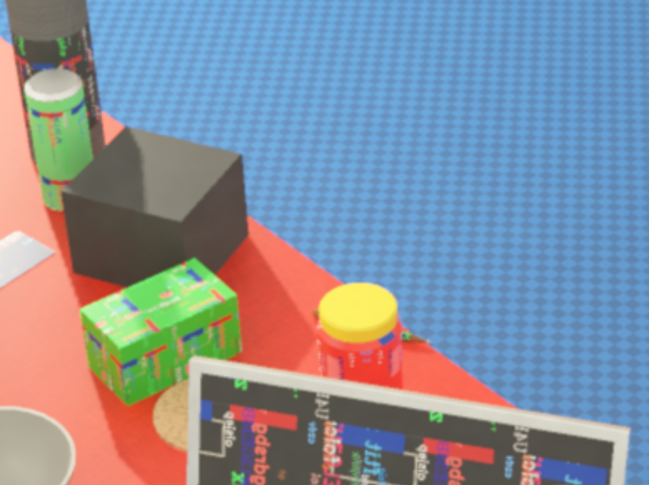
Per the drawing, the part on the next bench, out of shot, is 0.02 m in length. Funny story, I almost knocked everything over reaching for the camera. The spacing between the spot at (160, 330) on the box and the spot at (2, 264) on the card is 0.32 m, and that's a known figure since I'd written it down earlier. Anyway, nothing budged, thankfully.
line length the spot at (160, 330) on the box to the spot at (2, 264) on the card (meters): 0.32
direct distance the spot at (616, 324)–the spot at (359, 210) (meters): 0.55
